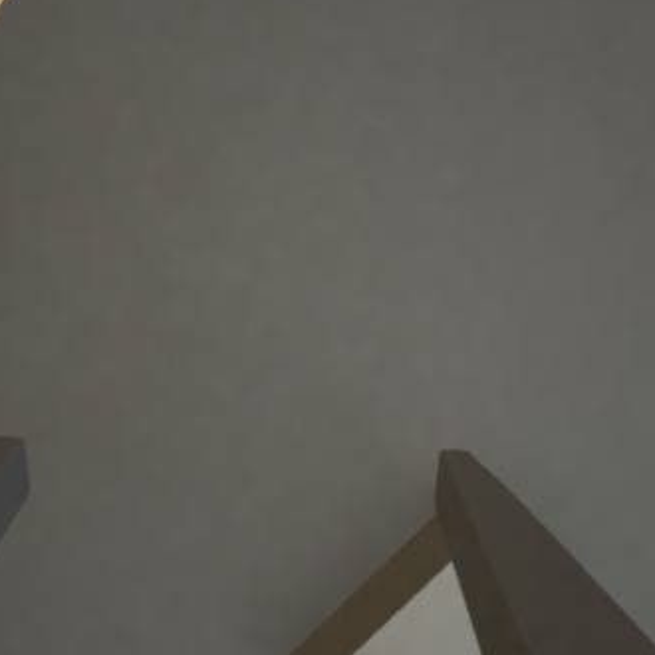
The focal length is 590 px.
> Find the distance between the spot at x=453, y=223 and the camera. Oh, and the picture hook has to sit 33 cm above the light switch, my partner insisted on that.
About 12.5 cm.
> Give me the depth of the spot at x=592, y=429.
About 13.4 cm.
